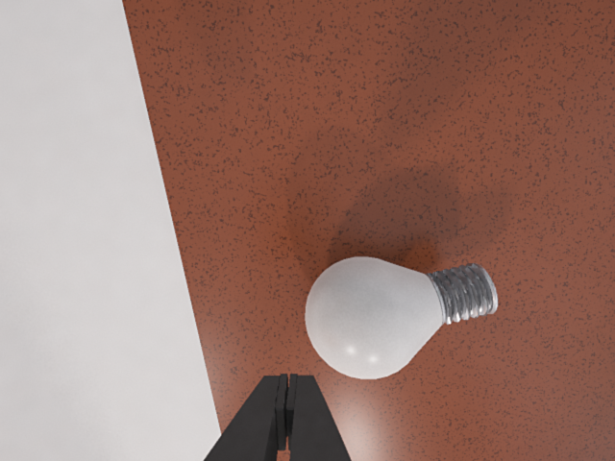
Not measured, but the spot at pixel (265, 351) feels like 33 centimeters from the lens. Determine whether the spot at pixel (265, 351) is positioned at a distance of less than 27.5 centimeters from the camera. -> Yes
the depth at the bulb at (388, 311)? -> Approx. 12.7 centimeters
